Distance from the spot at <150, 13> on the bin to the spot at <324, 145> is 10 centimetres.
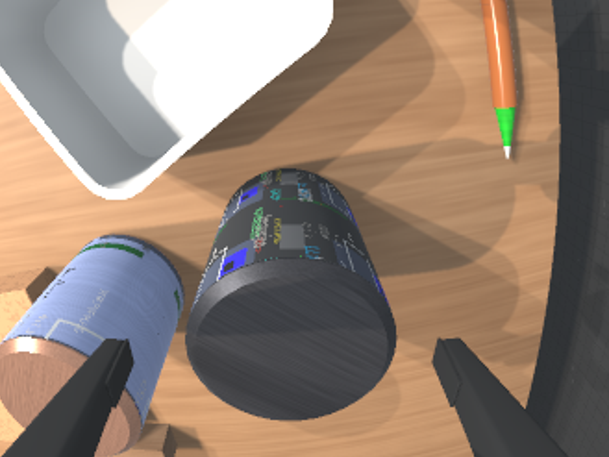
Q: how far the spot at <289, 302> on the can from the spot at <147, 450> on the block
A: about 20.5 centimetres
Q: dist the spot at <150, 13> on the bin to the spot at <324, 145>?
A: 10 centimetres
